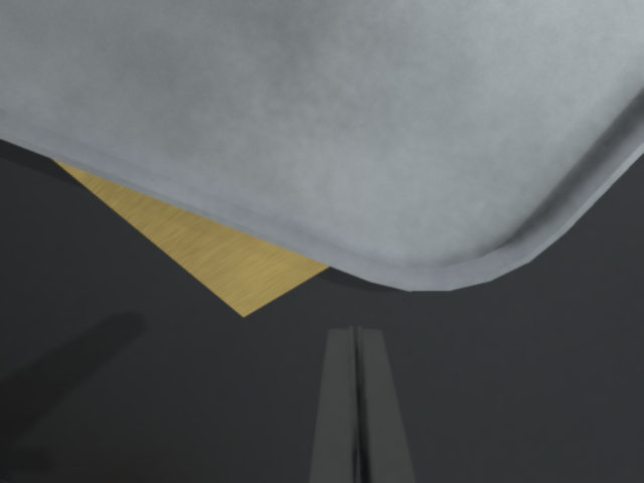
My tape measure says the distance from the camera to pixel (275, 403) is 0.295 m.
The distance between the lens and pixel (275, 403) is 0.295 m.
